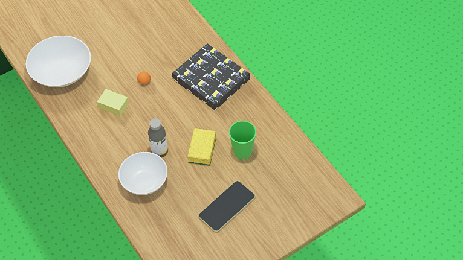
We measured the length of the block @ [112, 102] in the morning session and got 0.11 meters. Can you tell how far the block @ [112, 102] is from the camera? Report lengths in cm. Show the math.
True size ≈ 11.0 cm (given)
Edge pixels: (99, 97), (125, 107)
Size in the image = sqrt((125 - 99)^2 + (107 - 97)^2) = 28 px
Focal length ≈ 810 px
Depth = focal length * true size / size in the image = 810 * 11.0 / 28 = 318.2 cm
